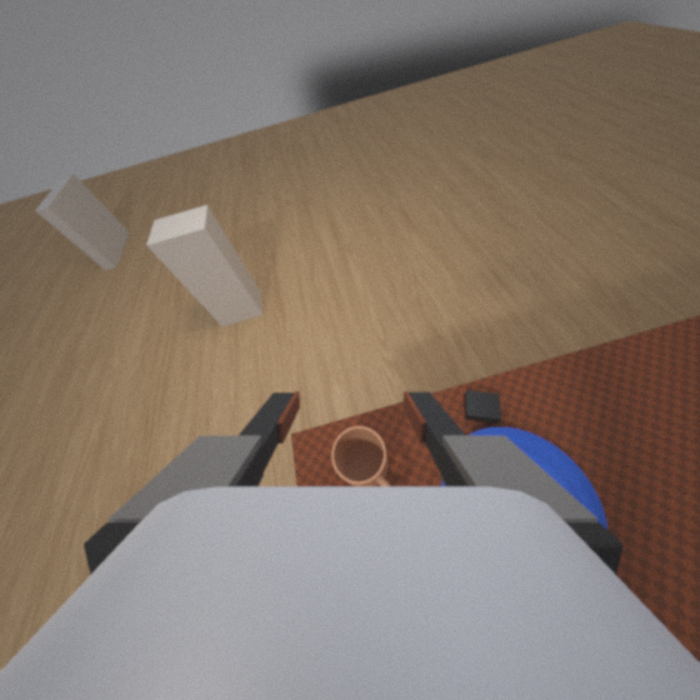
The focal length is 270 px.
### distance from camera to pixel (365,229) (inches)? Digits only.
77.3

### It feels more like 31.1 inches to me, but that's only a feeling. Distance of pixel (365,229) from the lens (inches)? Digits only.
77.3

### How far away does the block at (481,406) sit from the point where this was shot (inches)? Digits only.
17.2

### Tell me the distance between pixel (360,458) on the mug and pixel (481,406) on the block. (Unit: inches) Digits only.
8.6

